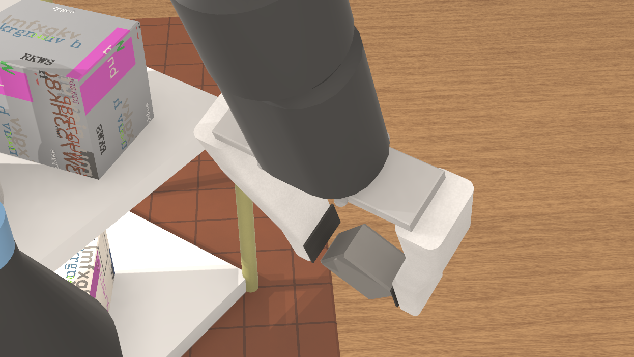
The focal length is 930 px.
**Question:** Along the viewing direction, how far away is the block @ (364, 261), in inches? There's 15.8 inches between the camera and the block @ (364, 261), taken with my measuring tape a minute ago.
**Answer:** 15.8 inches

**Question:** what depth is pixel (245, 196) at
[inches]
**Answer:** ~25.9 inches

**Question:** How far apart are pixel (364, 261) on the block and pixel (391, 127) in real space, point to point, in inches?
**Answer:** ~78.6 inches

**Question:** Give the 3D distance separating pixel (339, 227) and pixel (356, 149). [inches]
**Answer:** ~71.2 inches

